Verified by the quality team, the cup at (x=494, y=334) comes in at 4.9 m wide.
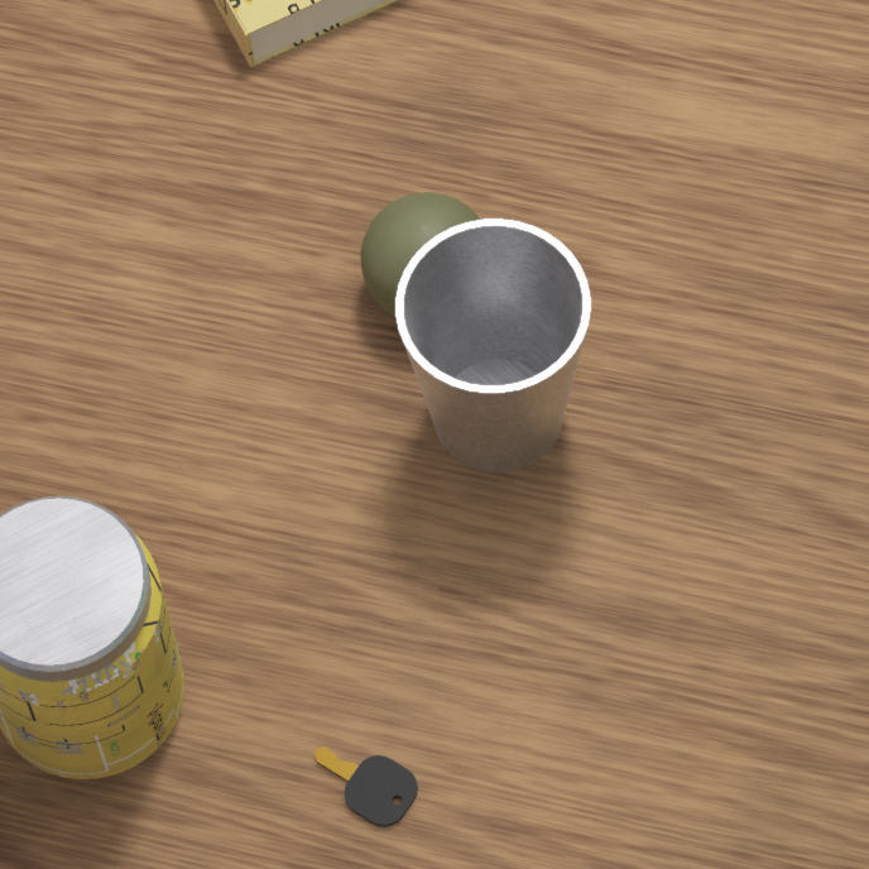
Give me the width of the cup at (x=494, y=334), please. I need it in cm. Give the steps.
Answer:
4.9 m can't be right, so I'll go by the picture.
Depth ≈ 158.5 cm
Edges: (396, 319), (576, 366)
Size in the image = √((576 − 396)² + (366 − 319)²) = 186 px
Focal length ≈ 3920 px
Actual size = depth × size in the image / focal length = 158.5 × 186 / 3920 = 7.5 cm
